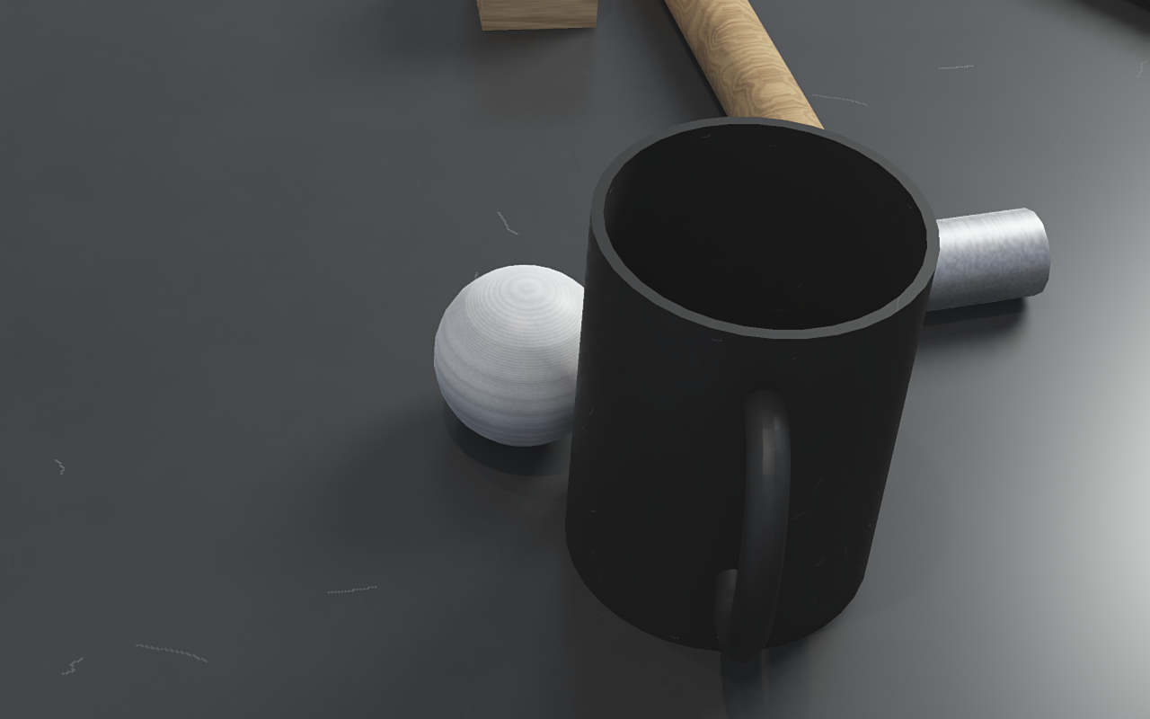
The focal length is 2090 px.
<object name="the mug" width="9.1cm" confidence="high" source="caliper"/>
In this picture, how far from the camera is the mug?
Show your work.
Actual size = 9.1 cm (your figure)
Opposite edges: (580, 349), (899, 423)
Apparent size = √((899 - 580)² + (423 - 349)²) = 327 px
Depth = focal length × actual size / apparent size = 2090 × 9.1 / 327 = 58.2 cm
